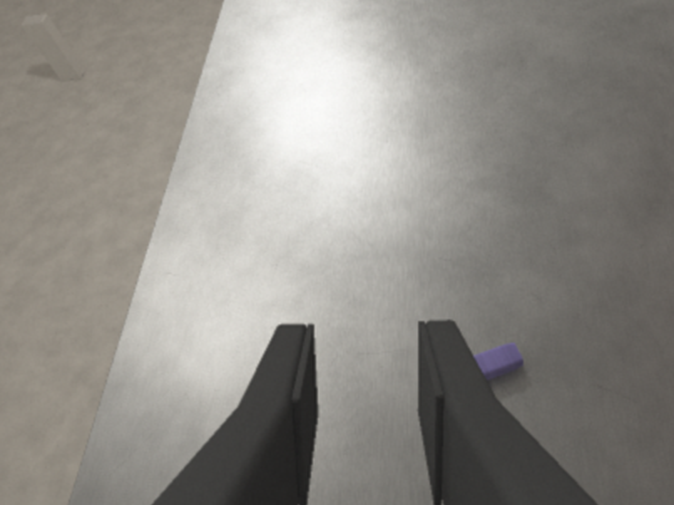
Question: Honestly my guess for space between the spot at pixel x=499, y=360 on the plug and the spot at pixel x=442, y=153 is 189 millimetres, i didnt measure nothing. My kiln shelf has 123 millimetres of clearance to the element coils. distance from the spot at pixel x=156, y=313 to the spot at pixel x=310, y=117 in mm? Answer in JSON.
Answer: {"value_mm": 226}

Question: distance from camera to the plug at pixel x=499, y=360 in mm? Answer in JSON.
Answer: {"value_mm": 363}

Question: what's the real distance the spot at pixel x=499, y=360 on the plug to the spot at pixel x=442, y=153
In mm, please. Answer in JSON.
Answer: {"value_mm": 198}

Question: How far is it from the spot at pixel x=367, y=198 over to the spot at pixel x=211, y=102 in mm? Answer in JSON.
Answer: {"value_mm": 213}

